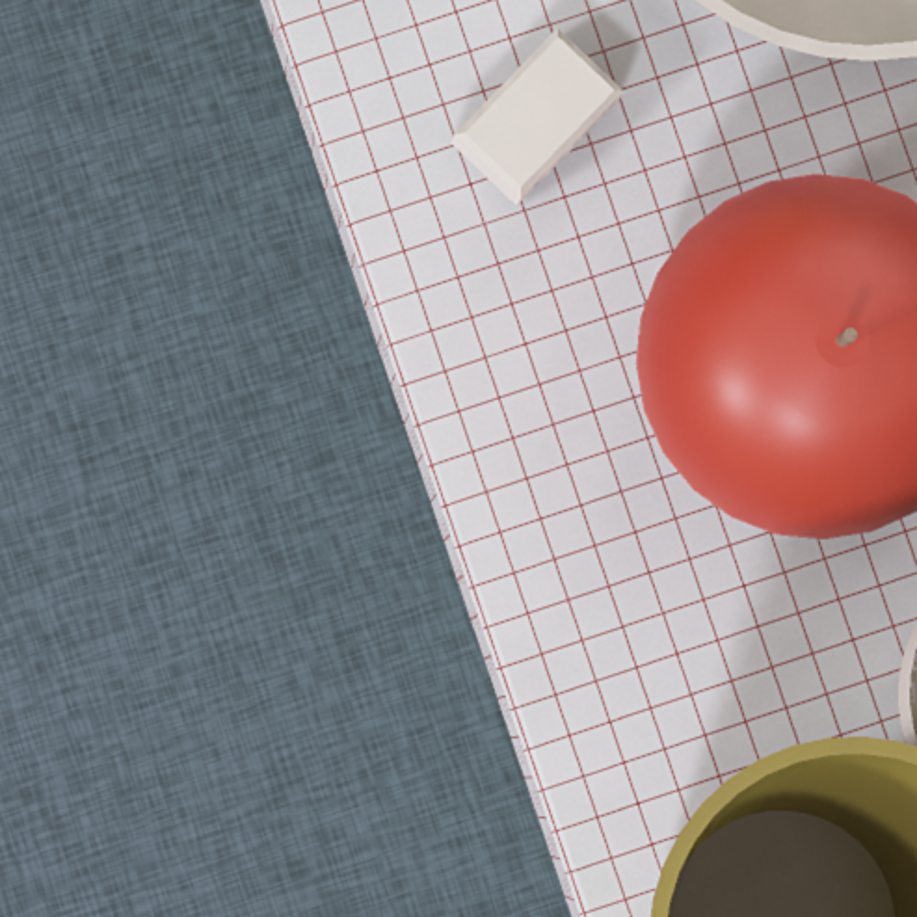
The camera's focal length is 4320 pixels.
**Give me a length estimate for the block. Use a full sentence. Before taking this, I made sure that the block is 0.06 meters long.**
Along its longest axis, the block measures 0.06 meters.

